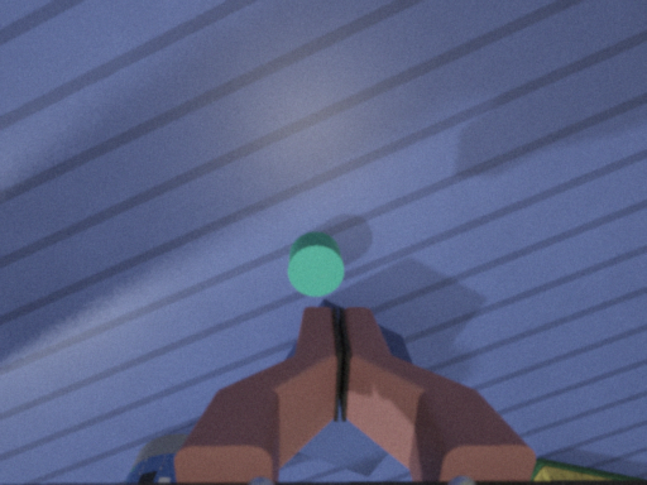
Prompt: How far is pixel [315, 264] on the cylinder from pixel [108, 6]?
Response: 5.8 in

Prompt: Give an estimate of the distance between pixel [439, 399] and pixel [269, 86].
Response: 6 in

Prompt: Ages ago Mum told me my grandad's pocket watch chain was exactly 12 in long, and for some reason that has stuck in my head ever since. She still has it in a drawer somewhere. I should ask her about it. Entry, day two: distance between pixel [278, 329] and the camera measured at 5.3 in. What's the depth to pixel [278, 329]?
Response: 5.3 in

